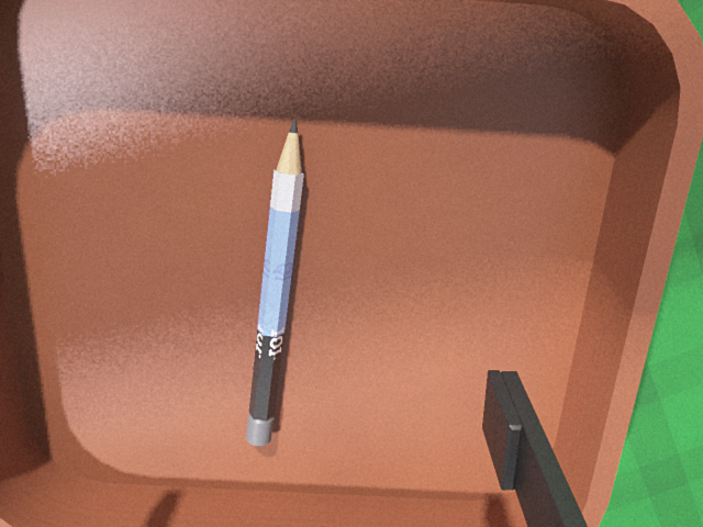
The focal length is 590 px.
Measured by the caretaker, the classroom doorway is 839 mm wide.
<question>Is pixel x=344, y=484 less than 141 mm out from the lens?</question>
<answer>nope</answer>
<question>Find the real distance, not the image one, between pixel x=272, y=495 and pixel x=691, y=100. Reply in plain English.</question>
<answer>Straight-line distance, pixel x=272, y=495 to pixel x=691, y=100: 166 mm.</answer>
